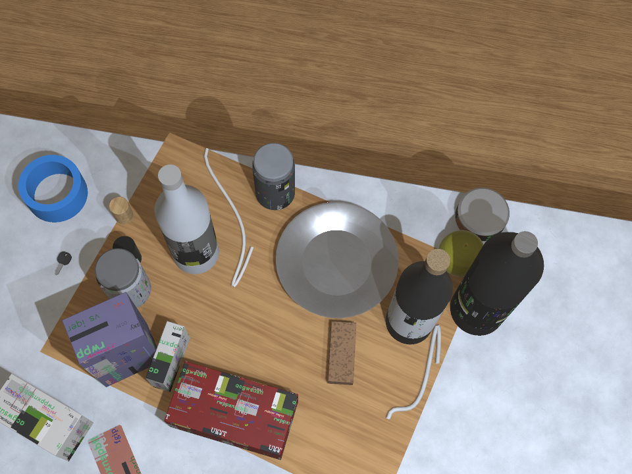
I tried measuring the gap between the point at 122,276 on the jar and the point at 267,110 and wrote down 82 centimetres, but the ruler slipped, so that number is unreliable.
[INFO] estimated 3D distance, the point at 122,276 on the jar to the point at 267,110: 100 centimetres.
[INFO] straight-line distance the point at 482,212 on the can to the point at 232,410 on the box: 51 centimetres.
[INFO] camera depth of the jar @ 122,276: 125 centimetres.
